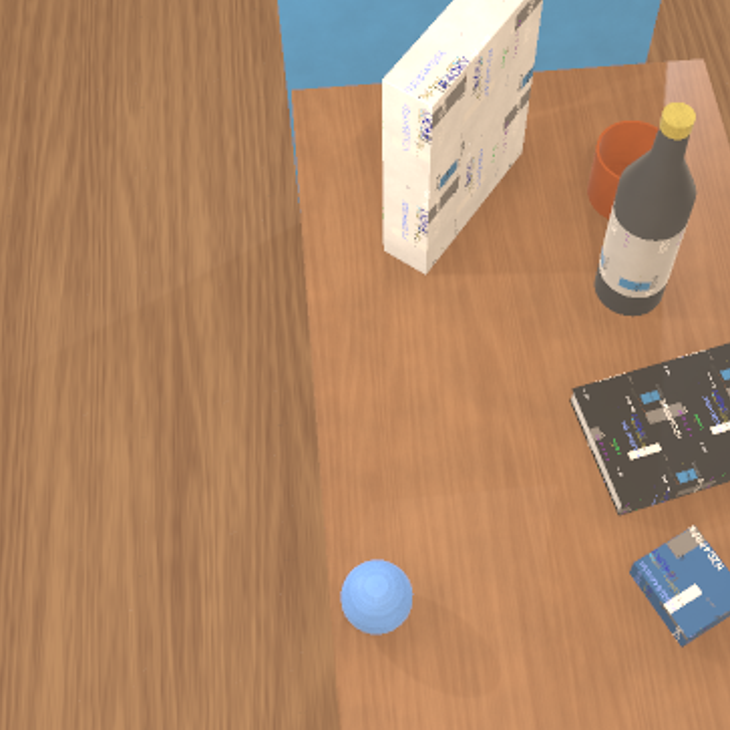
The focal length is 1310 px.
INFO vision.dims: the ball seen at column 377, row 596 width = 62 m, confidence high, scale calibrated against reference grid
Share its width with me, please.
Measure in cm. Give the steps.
62 m can't be right, so I'll go by the picture.
Depth ≈ 118.8 cm
Edge pixels: (342, 597), (411, 597)
Size in pixels = 411 − 342 = 69 px
Physical size = depth × size in pixels / focal length = 118.8 × 69 / 1310 = 6.3 cm
